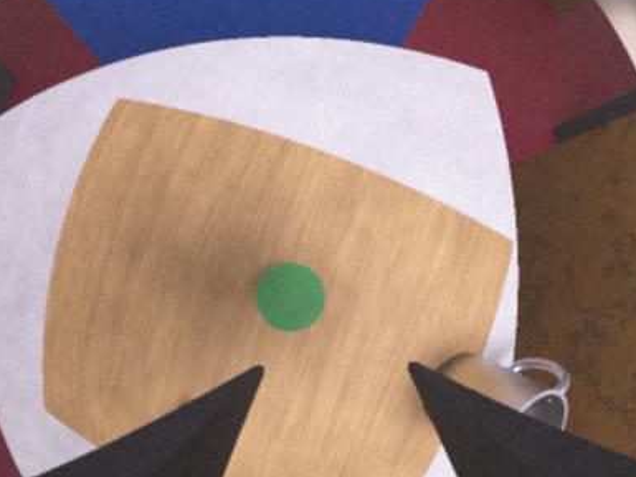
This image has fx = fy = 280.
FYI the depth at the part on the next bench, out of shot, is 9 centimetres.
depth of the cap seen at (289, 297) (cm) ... 19
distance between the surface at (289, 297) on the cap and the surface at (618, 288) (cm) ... 51
